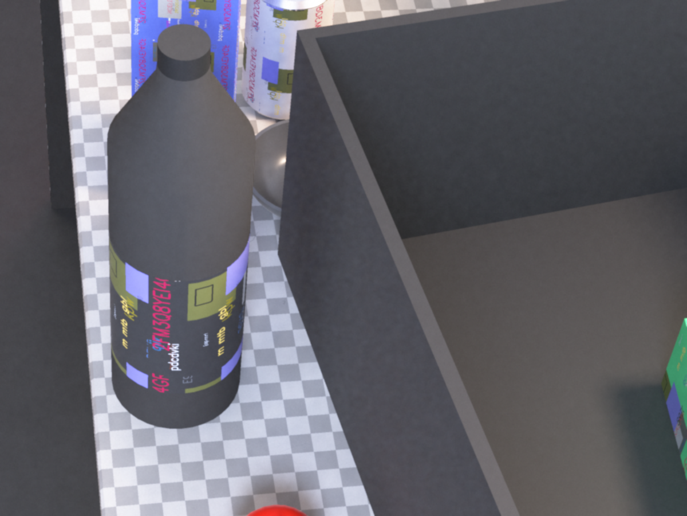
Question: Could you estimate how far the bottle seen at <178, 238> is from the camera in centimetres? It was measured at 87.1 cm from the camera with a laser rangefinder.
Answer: 87.1 cm

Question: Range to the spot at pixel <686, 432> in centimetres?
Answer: about 99.1 cm

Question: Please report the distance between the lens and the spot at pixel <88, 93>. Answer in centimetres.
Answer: about 114.9 cm

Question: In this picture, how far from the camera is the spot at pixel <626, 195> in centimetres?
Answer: about 112.3 cm

